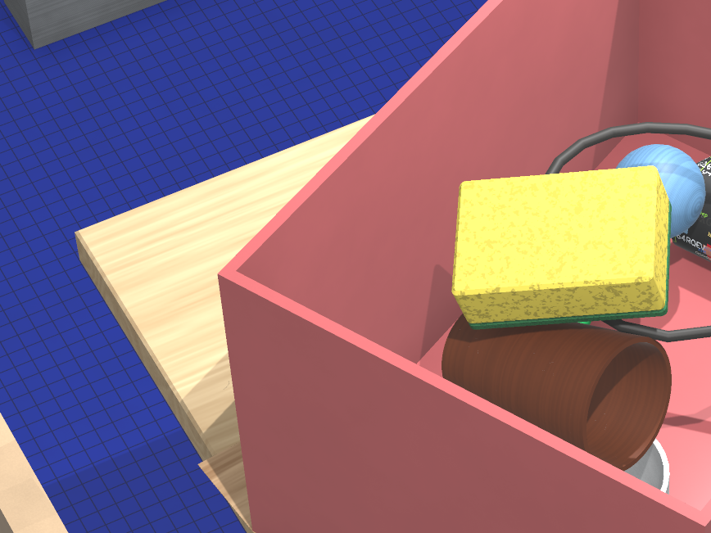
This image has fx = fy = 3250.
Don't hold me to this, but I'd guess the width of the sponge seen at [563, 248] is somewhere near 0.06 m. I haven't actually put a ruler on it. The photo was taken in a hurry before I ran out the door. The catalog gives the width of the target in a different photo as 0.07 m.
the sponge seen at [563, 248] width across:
0.08 m
